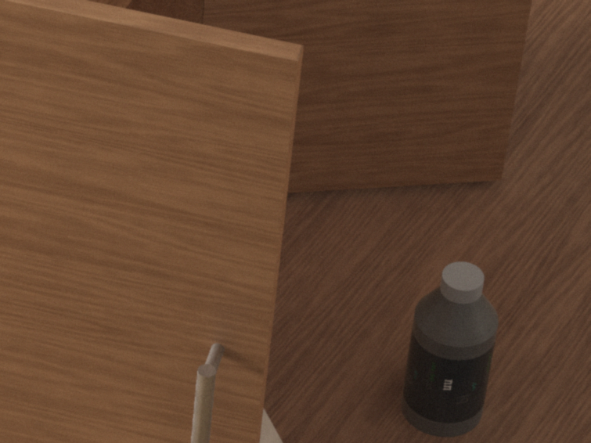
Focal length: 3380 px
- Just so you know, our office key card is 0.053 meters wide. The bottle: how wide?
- 0.06 meters.
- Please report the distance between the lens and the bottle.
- 2.42 meters.
